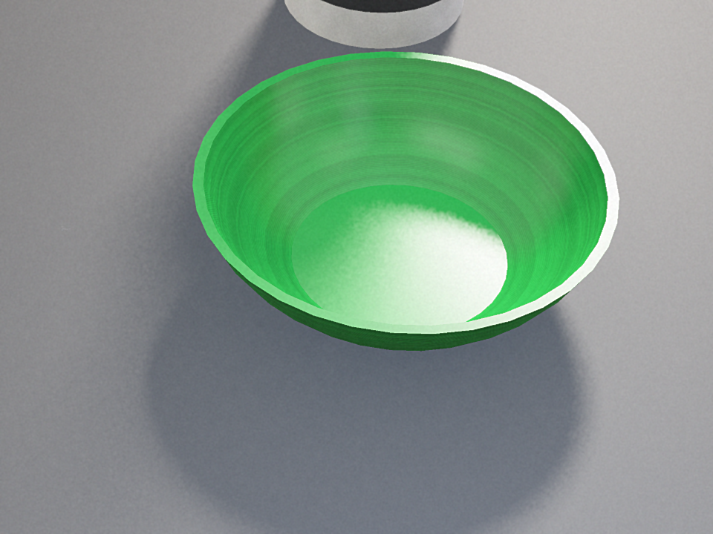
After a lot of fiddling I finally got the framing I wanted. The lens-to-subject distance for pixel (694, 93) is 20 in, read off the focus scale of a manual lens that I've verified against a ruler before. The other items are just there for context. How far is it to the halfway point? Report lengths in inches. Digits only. 10
